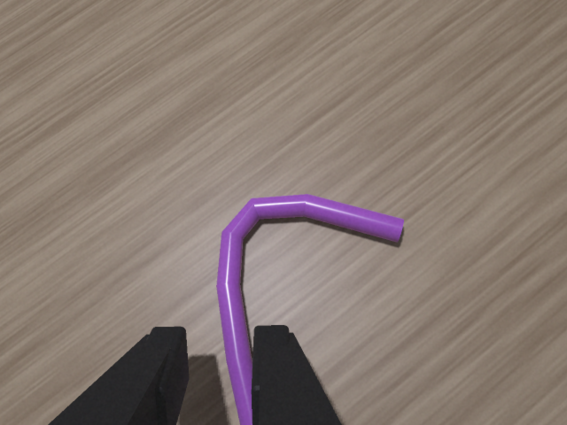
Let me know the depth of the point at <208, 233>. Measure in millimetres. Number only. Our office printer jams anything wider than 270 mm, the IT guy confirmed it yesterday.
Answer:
121
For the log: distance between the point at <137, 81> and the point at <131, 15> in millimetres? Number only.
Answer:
29
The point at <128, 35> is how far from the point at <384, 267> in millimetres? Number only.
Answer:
114
